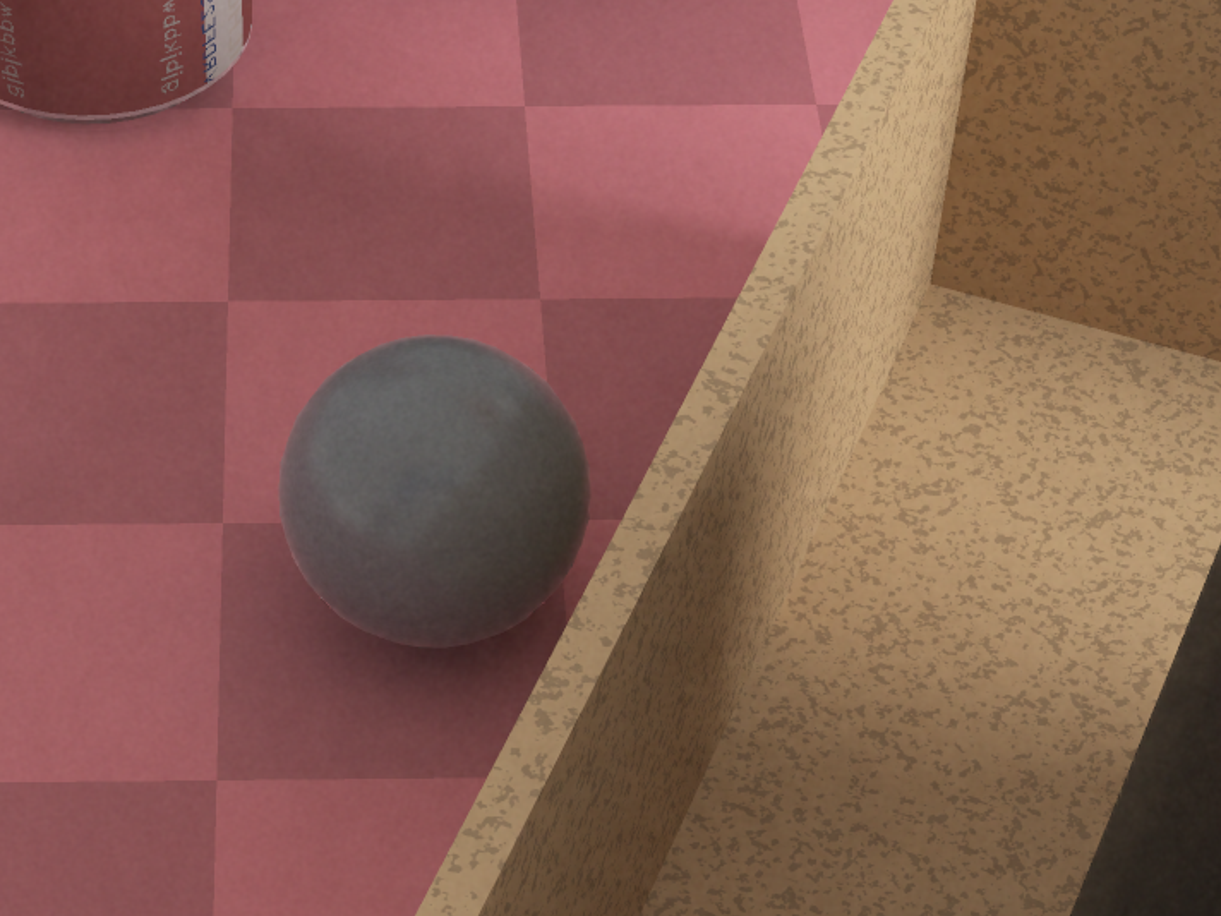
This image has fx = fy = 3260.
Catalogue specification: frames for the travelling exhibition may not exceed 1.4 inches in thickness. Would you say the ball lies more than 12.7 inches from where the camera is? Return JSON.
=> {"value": true}
